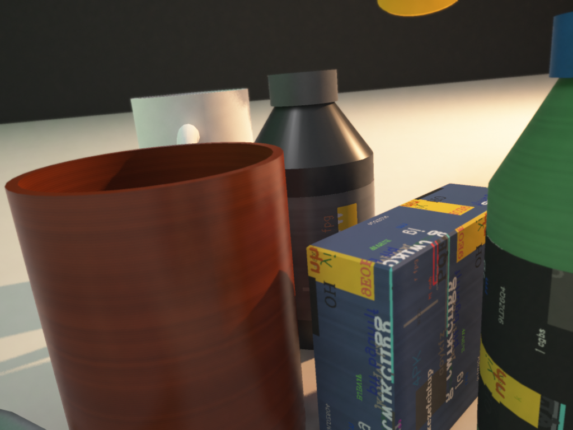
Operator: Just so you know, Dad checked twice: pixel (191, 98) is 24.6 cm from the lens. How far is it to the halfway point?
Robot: 12.3 cm
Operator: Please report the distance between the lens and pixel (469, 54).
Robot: 298.1 cm
